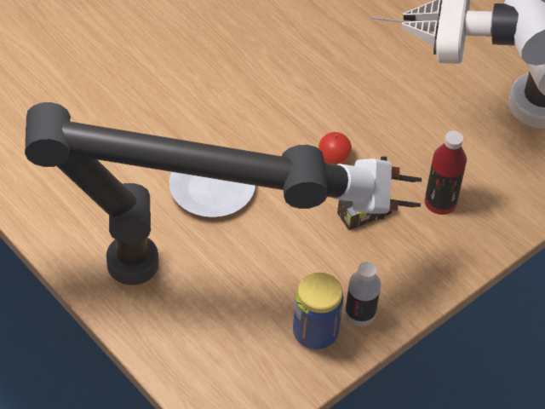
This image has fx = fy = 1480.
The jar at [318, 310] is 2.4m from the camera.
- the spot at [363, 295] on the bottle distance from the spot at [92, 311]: 0.5m
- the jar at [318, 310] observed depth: 2.4m
